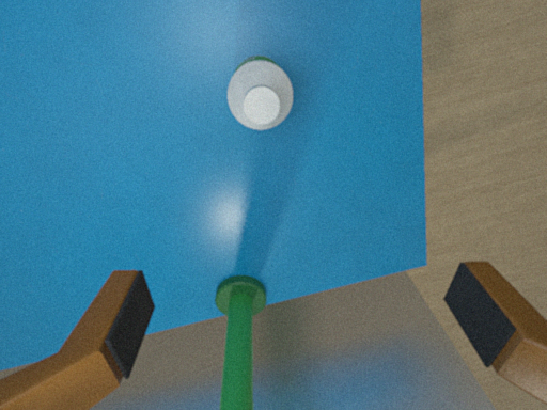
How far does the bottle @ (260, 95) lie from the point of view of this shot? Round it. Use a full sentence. The z-distance from the camera to the bottle @ (260, 95) is 10 inches.
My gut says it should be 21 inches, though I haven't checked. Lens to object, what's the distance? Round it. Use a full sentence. The distance from the camera to the bottle @ (260, 95) is 10 inches.
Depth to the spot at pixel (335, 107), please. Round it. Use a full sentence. The distance between the lens and the spot at pixel (335, 107) is 15 inches.
